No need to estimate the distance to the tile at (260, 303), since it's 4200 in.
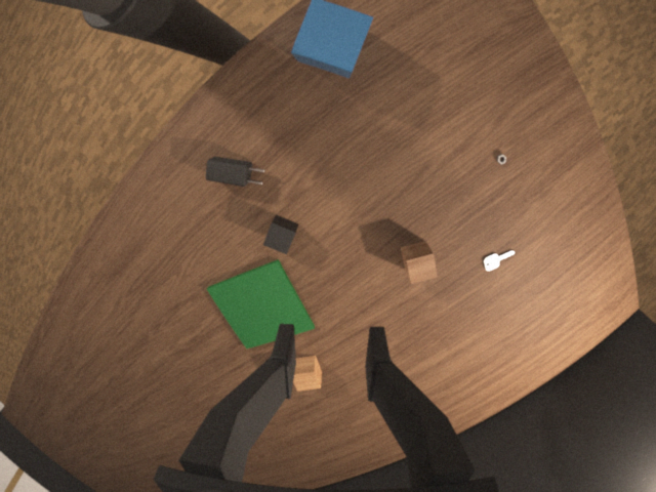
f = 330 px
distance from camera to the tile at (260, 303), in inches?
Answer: It looks closer to 15.2 in, so I'd double-check that 4200 in.
